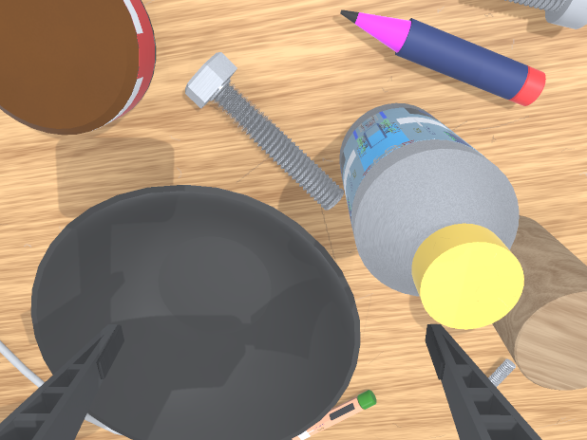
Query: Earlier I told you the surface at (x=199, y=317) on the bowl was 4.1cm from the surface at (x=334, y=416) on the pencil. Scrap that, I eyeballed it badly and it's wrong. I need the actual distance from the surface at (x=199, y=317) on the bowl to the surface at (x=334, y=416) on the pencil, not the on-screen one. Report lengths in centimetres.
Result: 12.2cm
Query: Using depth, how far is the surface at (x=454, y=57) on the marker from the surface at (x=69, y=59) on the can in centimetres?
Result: 18.2cm
